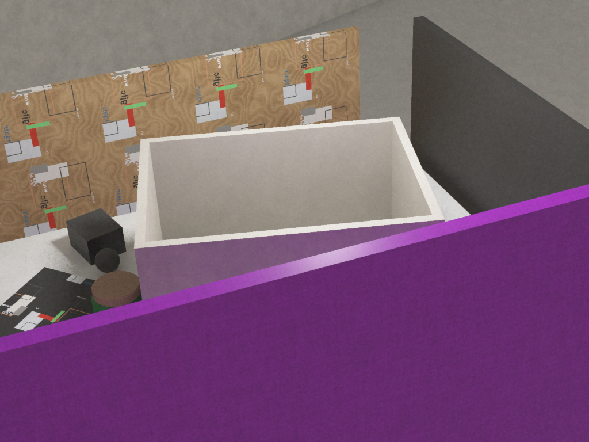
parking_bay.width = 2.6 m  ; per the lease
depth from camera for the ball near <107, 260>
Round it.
1.6 m.
